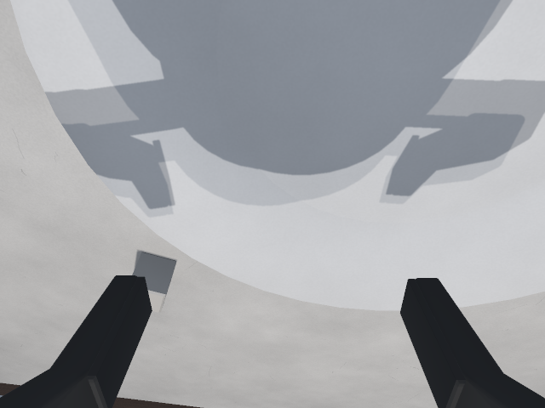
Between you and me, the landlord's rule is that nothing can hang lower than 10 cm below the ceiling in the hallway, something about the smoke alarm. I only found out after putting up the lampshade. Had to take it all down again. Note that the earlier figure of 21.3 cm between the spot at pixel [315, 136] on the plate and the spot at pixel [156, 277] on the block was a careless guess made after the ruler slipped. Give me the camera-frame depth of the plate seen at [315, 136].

11.4 cm

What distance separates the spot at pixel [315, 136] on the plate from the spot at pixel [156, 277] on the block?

10.2 cm

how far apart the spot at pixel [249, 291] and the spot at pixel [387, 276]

7.6 cm

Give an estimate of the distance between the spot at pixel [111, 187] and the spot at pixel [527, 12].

12.5 cm

